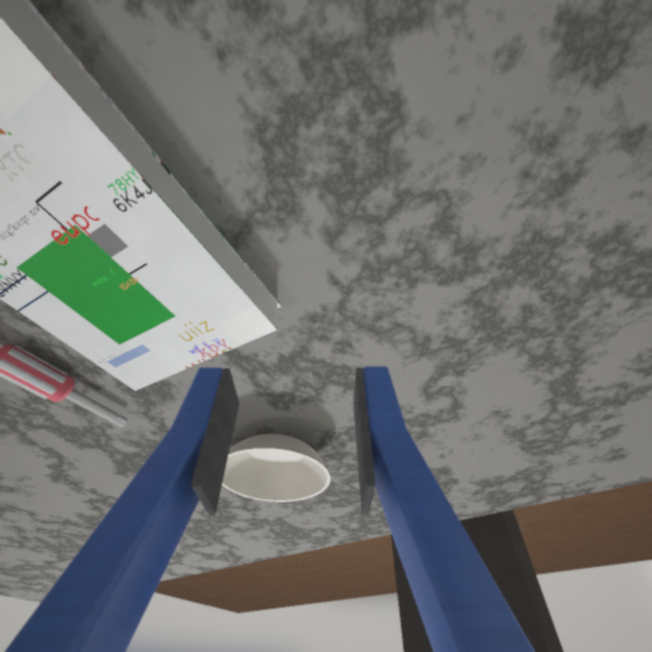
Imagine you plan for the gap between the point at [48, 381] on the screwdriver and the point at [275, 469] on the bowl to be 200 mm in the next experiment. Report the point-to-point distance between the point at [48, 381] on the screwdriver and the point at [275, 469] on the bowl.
~247 mm.

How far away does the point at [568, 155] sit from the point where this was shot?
~188 mm.

